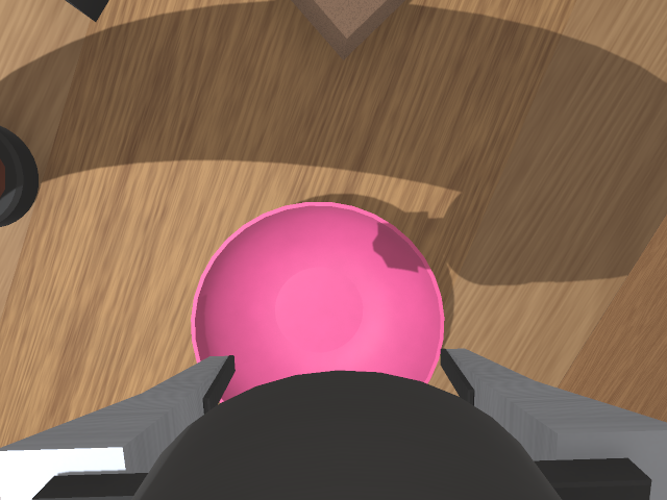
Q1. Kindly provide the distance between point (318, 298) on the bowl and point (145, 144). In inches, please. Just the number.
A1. 7.9

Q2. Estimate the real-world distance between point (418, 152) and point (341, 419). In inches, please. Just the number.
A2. 12.7

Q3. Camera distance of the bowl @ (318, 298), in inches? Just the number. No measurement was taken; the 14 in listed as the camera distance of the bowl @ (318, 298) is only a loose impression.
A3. 13.7

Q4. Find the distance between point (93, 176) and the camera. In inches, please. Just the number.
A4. 13.1

